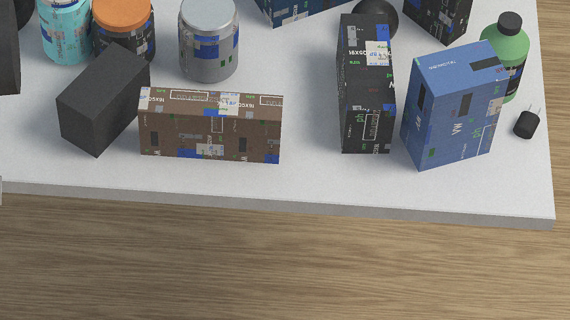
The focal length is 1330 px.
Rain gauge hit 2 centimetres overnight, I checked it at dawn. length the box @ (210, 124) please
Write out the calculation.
Depth ≈ 163.0 cm
Opposite edges: (138, 120), (280, 129)
Size in the image = √((280 − 138)² + (129 − 120)²) = 142 px
True size = depth × size in the image / focal length = 163.0 × 142 / 1330 = 17.4 cm
